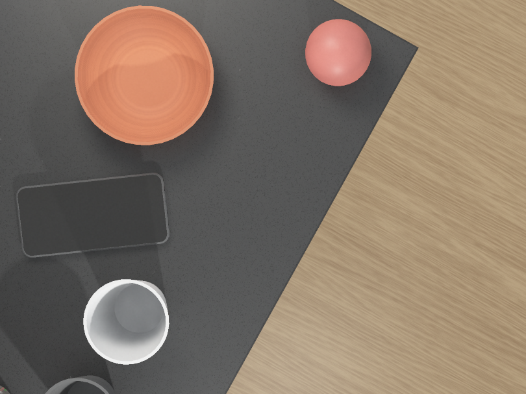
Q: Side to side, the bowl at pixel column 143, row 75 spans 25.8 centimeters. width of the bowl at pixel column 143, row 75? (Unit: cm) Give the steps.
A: Real size ≈ 25.8 cm (as stated)
No estimate is needed, so the answer is 25.8 cm.
